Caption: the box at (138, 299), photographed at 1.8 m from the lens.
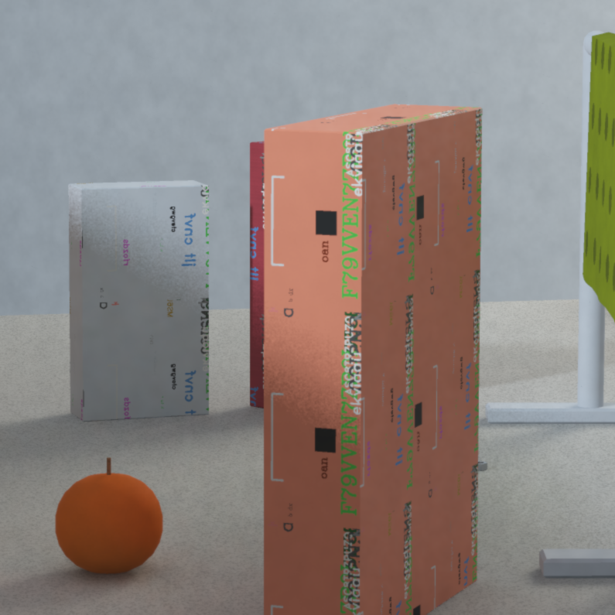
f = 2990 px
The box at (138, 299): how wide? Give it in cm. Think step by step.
Depth ≈ 180.0 cm (from the question)
Edge pixels: (70, 300), (208, 300)
Apparent size = 208 − 70 = 138 px
Real size = depth × apparent size ÷ focal length = 180.0 × 138 ÷ 2990 = 8.3 cm
